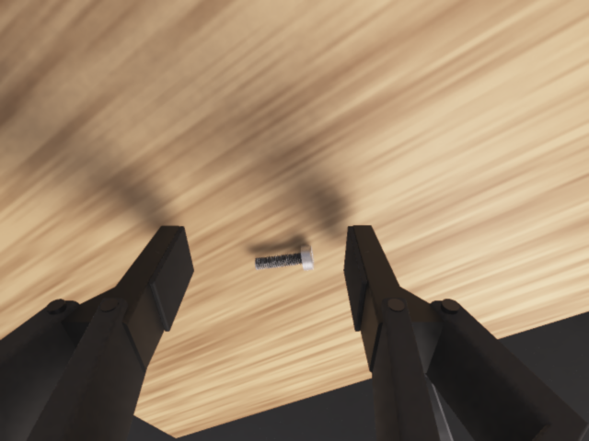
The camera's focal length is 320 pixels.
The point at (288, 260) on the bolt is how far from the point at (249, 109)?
6.6 cm
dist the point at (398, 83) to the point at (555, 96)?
5.5 cm
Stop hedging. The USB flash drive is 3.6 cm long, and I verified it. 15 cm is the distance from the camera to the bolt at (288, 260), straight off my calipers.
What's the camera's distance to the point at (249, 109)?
12 cm
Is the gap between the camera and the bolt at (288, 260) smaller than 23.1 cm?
Yes
